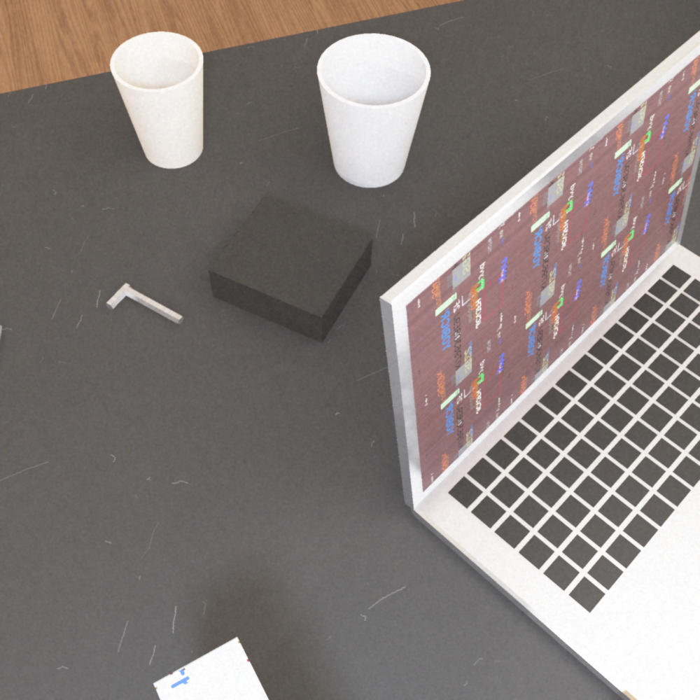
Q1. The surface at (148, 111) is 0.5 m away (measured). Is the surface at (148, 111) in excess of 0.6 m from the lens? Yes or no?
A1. No

